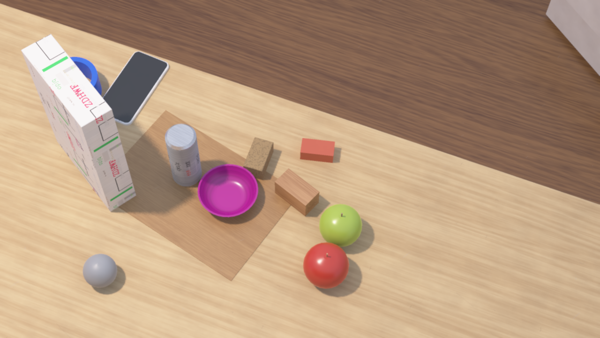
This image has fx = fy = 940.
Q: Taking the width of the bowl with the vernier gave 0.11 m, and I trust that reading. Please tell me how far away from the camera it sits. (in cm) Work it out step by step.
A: True span = 11.0 cm (as stated)
Opposite edges: (198, 190), (257, 190)
Span in pixels = 257 - 198 = 59 px
Distance = focal length × true span / span in pixels = 940 × 11.0 / 59 = 175.3 cm
